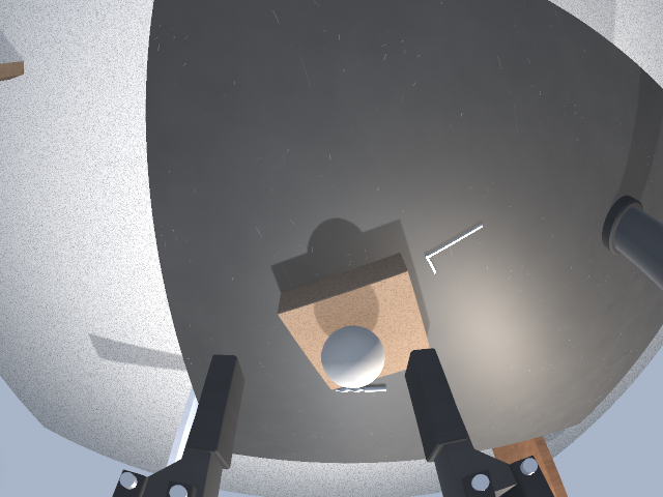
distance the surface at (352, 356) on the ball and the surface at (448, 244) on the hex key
About 15.7 centimeters
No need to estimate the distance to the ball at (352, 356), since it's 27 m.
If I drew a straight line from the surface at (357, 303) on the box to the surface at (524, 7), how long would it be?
About 36.1 centimeters
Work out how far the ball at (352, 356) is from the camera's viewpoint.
About 27.3 centimeters, going by the photo. Is 27 m a typo?
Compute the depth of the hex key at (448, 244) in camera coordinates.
About 31.8 centimeters
